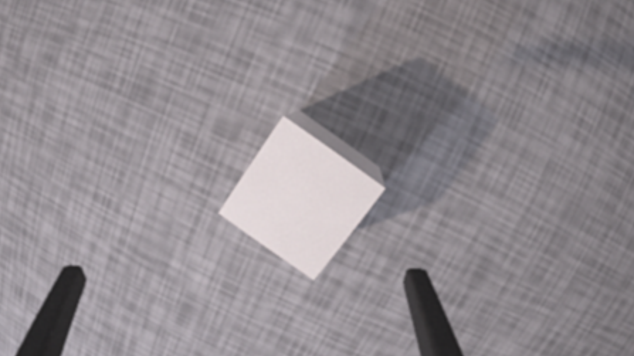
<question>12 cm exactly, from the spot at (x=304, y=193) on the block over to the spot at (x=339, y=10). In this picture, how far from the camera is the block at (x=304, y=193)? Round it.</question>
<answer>~22 cm</answer>
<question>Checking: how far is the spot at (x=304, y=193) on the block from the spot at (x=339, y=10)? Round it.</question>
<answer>12 cm</answer>
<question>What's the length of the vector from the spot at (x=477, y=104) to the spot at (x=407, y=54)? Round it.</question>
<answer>~5 cm</answer>
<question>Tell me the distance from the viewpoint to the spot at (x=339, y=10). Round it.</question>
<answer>~26 cm</answer>
